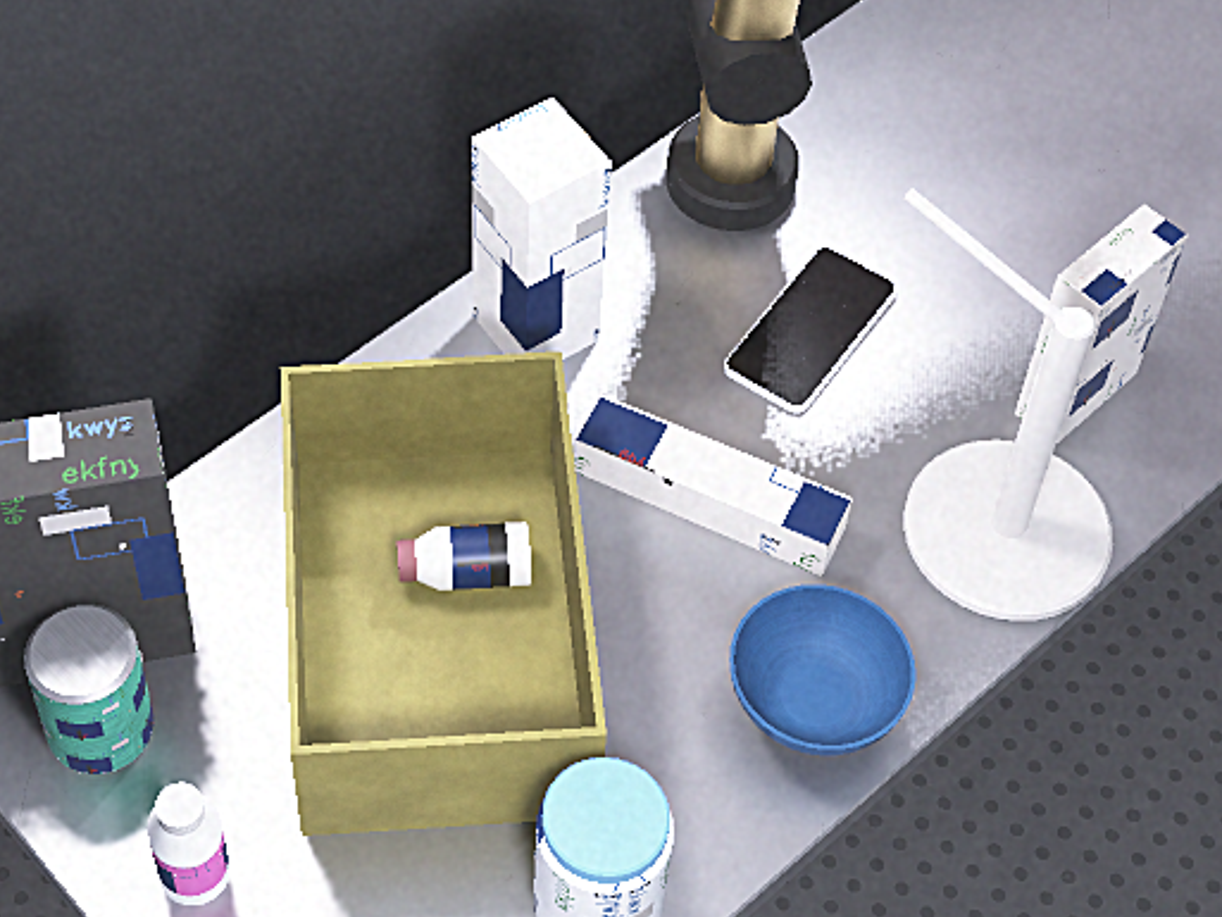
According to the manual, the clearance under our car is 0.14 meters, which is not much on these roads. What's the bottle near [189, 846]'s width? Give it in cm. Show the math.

Depth ≈ 150.3 cm
Edge pixels: (154, 852), (223, 835)
Apparent size = √((223 - 154)² + (852 - 835)²) = 71 px
Focal length ≈ 2370 px
True size = depth · apparent size / focal length = 150.3 · 71 / 2370 = 4.5 cm
